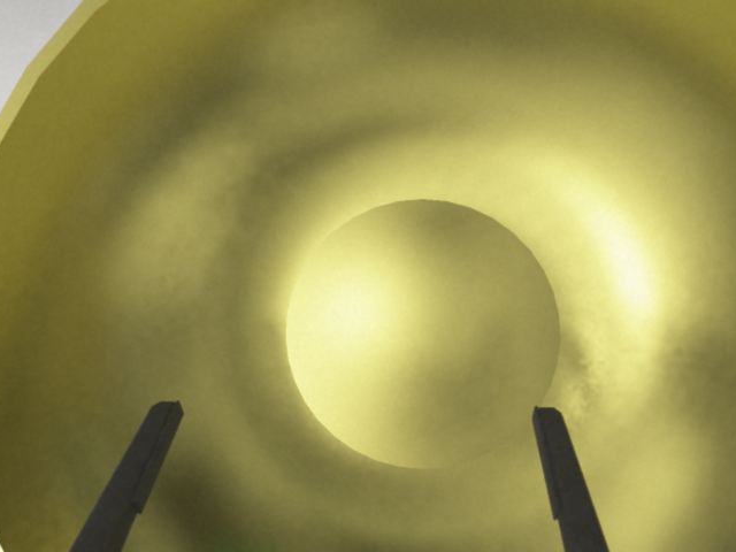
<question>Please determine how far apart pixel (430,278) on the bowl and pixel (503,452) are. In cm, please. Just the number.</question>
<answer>5.6</answer>
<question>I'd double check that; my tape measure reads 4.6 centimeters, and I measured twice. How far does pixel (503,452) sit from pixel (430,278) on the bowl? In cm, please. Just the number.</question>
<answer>4.6</answer>
